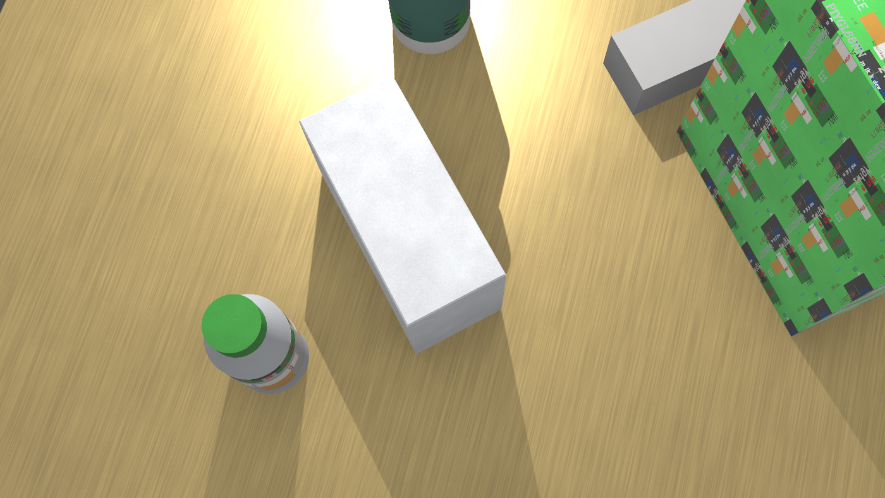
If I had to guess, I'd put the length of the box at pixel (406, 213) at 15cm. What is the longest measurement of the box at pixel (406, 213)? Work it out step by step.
Distance from the camera ~ 51.8 cm
Endpoints: (347, 97), (467, 327)
Apparent size = sqrt((467 - 347)**2 + (327 - 97)**2) = 259 px
Focal length ~ 920 px
True size = distance from the camera * apparent size / focal length = 51.8 * 259 / 920 = 14.6 cm
